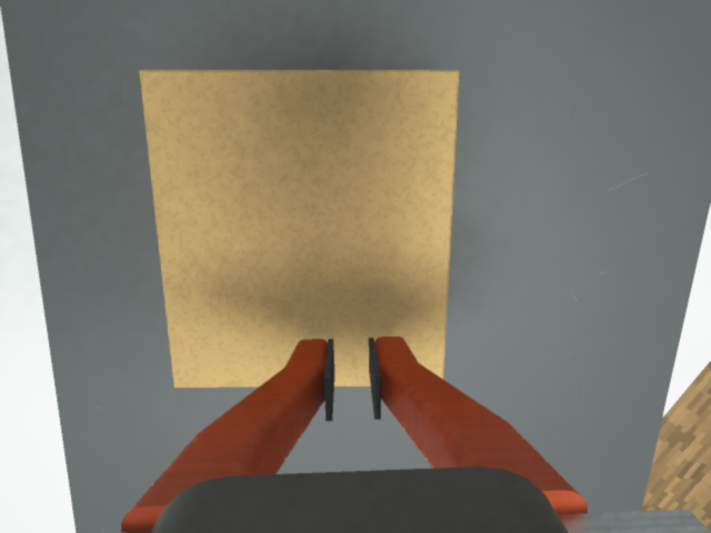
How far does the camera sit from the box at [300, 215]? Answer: That's 13.9 centimeters.
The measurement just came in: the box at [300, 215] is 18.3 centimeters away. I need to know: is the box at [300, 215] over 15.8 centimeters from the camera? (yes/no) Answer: yes
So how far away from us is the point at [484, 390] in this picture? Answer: The camera is 26.3 centimeters from the point at [484, 390].
